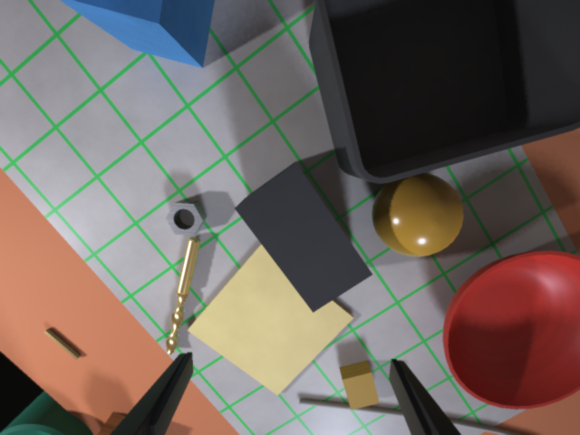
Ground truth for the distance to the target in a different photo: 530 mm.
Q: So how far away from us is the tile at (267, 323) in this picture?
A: 263 mm.
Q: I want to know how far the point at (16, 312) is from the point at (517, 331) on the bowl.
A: 449 mm.
